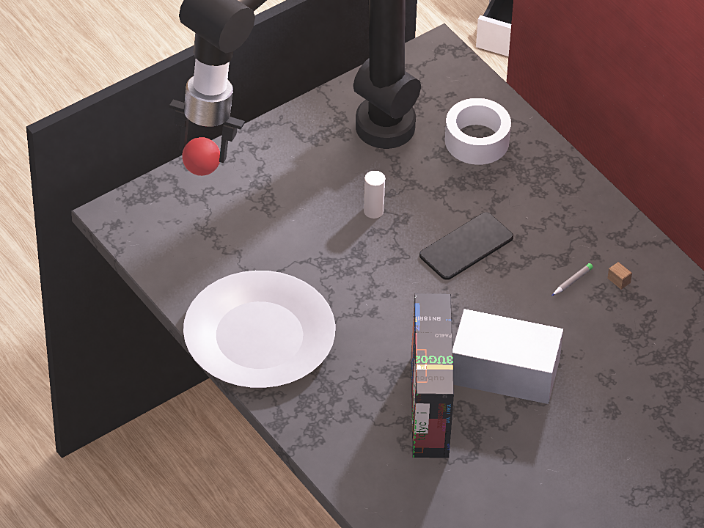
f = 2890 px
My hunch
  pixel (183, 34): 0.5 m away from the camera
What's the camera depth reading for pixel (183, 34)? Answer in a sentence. I'd estimate 6.15 m.
